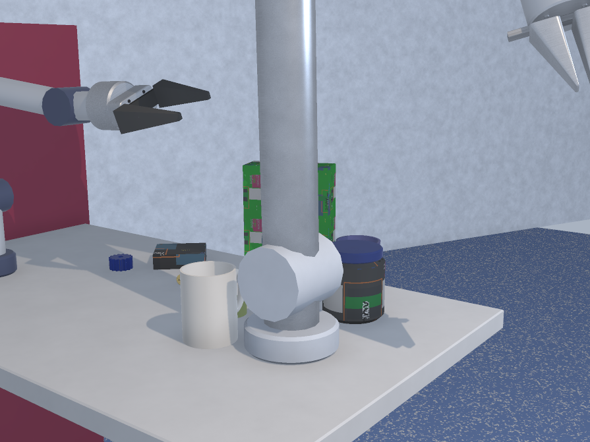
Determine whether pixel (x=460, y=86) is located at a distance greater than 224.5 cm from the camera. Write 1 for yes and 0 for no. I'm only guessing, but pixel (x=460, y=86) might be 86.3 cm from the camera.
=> 1
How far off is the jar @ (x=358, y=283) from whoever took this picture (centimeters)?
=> 99.2 cm
